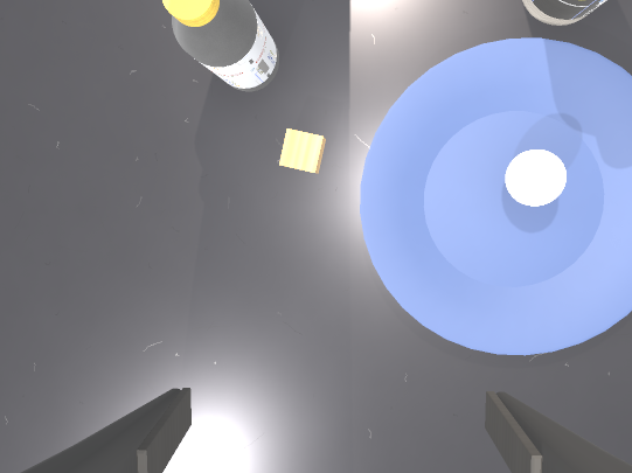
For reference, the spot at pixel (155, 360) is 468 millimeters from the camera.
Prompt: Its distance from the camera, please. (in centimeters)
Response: 46.8

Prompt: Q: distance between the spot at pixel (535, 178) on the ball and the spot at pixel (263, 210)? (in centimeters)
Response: 22.6

